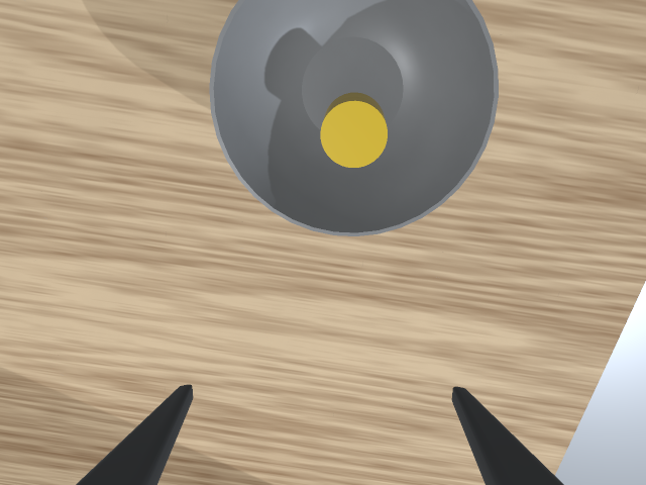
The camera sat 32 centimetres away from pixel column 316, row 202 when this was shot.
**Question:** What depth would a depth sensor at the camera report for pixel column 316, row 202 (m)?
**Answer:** 0.32 m

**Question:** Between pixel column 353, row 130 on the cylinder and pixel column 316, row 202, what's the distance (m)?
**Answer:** approx. 0.052 m

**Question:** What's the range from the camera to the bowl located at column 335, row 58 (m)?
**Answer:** approx. 0.312 m

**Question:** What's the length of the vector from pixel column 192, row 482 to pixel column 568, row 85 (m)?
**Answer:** approx. 0.46 m

